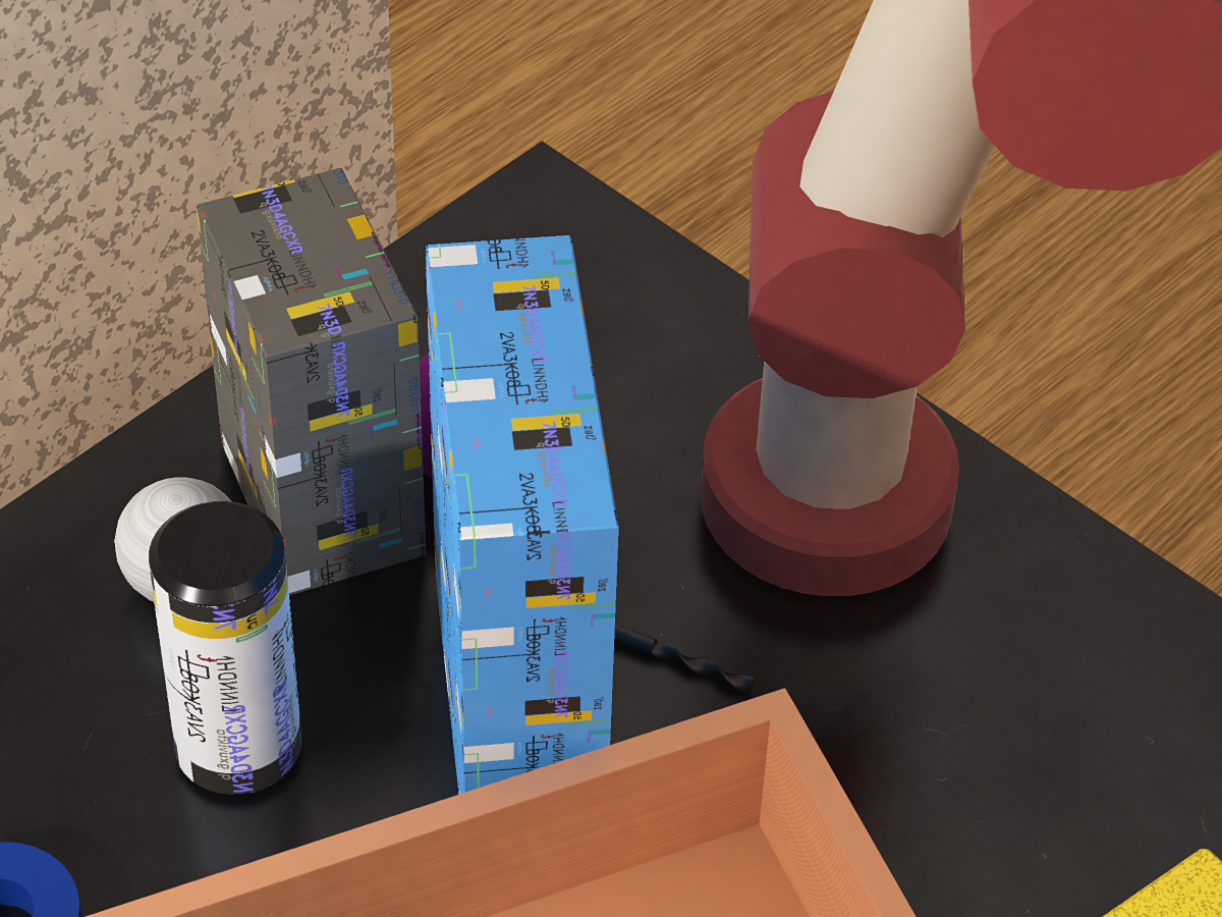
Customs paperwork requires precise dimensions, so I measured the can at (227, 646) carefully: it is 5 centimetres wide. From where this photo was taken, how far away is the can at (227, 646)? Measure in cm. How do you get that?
Real size ≈ 5.0 cm (from the question)
Endpoints: (162, 655), (292, 641)
Size in pixels = √((292 - 162)² + (655 - 641)²) = 131 px
Focal length ≈ 3020 px
Depth = focal length · real size / size in pixels = 3020 · 5.0 / 131 = 115.3 cm
